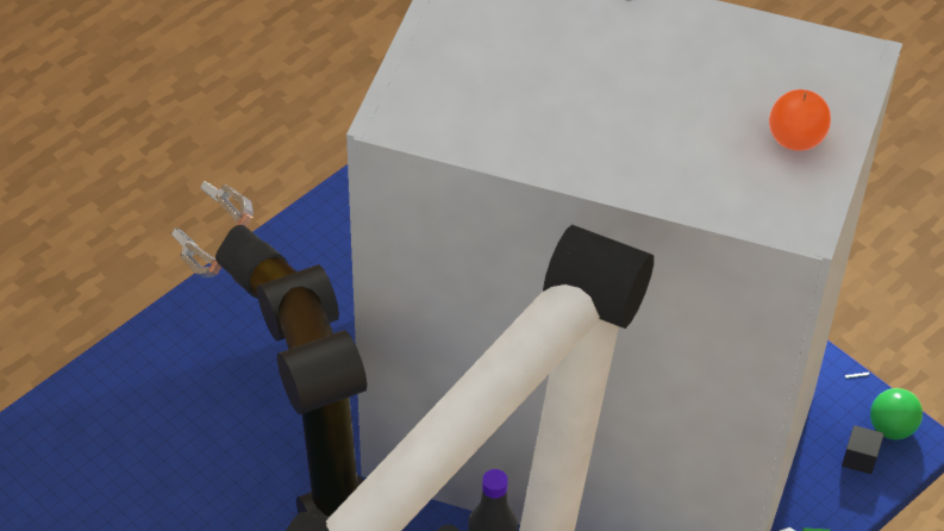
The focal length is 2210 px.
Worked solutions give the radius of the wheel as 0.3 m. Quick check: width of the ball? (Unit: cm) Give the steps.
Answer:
Depth: about 284.6 cm
Edge pixels: (870, 413), (921, 413)
Size in the image = 921 - 870 = 51 px
Real size = depth * size in the image / focal length = 284.6 * 51 / 2210 = 6.6 cm
